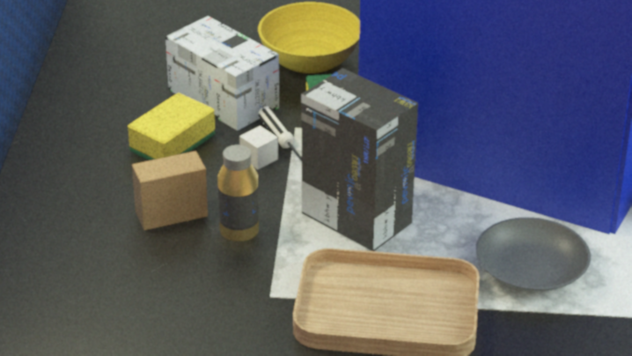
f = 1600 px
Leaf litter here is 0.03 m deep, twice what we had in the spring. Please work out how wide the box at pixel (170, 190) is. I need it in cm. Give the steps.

Distance: about 176.4 cm
Edges: (134, 198), (205, 183)
Apparent span = sqrt((205 - 134)^2 + (198 - 183)^2) = 73 px
Real span = distance * apparent span / focal length = 176.4 * 73 / 1600 = 8.0 cm
